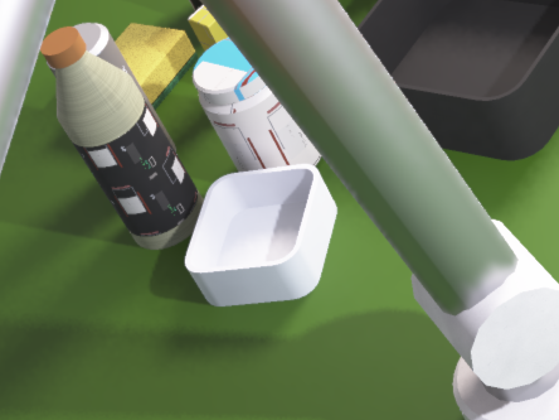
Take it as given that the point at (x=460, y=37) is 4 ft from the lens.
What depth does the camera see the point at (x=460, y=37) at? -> 4 ft.
